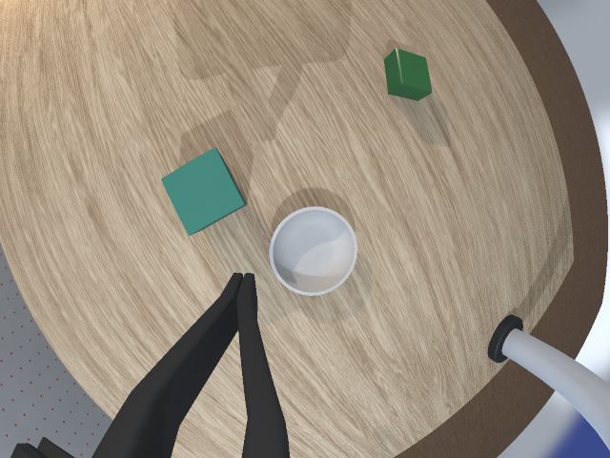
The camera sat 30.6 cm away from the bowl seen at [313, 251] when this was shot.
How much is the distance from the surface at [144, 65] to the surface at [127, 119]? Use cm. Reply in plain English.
The direct distance between the surface at [144, 65] and the surface at [127, 119] works out to 8.4 cm.
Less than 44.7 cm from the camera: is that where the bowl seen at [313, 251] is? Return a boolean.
true
